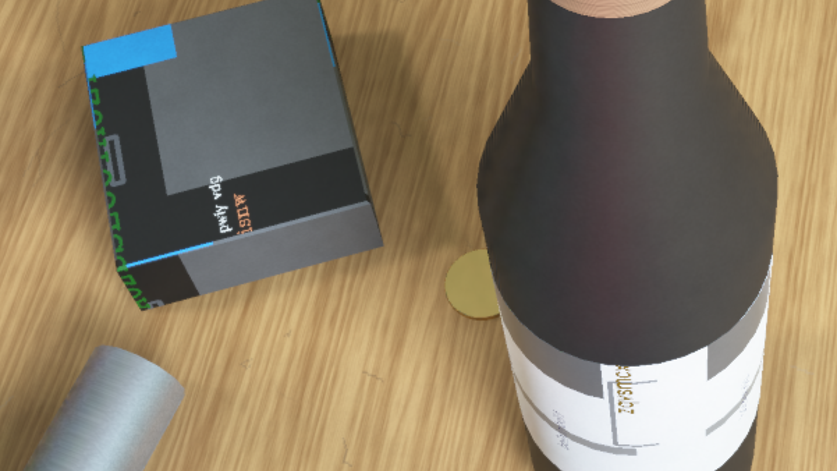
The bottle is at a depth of 308 mm.
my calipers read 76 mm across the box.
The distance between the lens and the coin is 520 mm.
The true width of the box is 76 mm.
